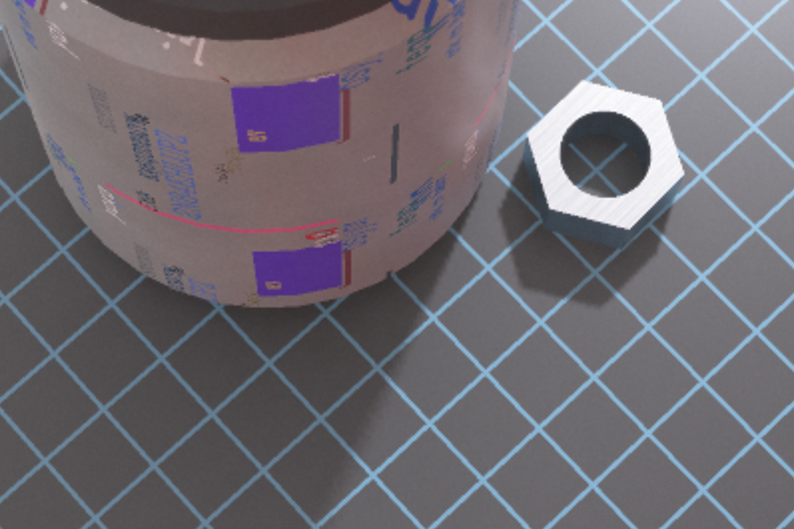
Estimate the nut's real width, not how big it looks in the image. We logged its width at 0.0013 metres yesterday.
Roughly 0.029 metres. The 0.0013 metres figure must have the wrong number or unit.
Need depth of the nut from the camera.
about 0.48 metres
